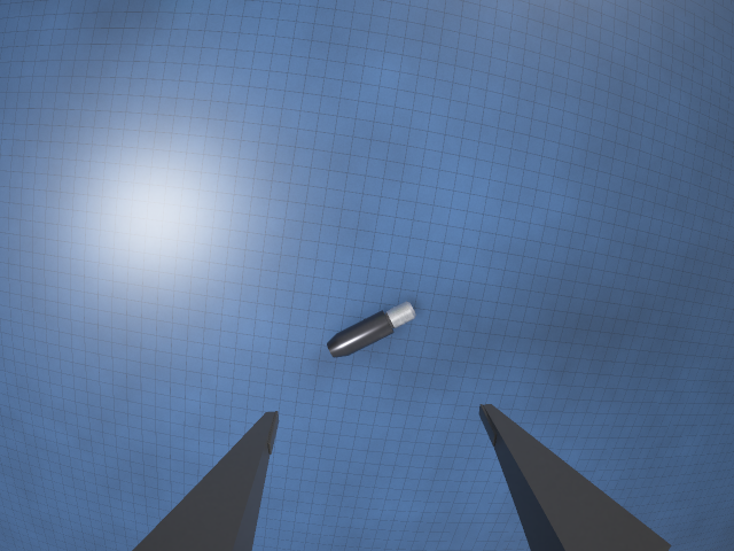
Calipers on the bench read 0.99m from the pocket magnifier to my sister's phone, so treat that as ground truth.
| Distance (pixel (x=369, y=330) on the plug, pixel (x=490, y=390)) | 0.08m |
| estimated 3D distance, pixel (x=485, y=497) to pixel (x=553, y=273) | 0.15m |
